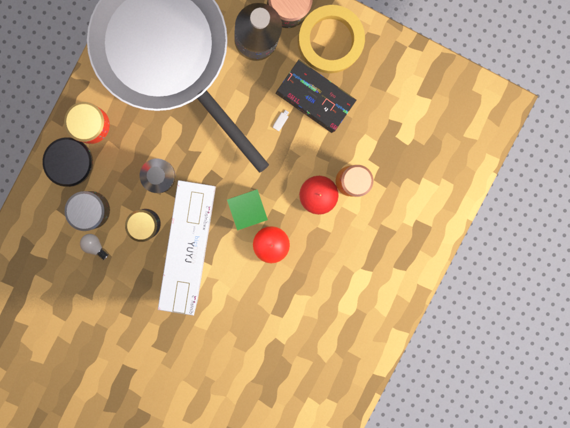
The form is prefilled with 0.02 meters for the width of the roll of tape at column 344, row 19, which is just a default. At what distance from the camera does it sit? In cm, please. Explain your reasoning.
Actual size ≈ 11.7 cm
Edge pixels: (306, 63), (355, 14)
Size in pixels = √((355 - 306)² + (63 - 14)²) = 69 px
Focal length ≈ 1400 px
Distance = focal length · actual size / size in pixels = 1400 · 11.7 / 69 = 237.4 cm
